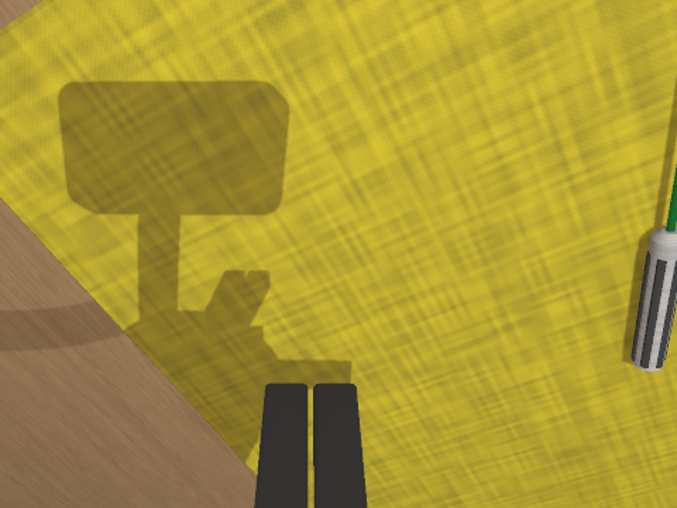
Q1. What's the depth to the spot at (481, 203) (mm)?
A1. 234

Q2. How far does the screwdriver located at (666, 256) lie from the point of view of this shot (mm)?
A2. 234

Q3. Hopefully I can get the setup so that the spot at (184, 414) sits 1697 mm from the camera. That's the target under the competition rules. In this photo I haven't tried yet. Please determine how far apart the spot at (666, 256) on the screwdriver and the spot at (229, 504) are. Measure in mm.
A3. 1765

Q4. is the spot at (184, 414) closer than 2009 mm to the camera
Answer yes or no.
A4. yes

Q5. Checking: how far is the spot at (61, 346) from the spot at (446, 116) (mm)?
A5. 1426

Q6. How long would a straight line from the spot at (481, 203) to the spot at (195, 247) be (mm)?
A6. 116

